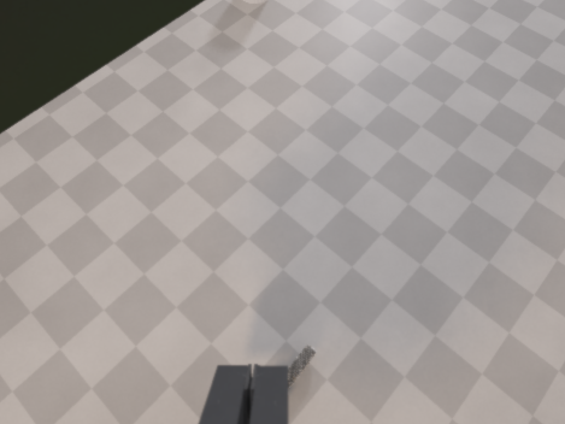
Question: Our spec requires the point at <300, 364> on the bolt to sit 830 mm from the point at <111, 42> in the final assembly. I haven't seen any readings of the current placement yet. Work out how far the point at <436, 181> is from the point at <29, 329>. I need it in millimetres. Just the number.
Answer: 183

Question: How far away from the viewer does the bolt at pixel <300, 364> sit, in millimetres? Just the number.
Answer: 152

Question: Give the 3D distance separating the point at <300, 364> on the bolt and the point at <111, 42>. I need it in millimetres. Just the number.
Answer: 606

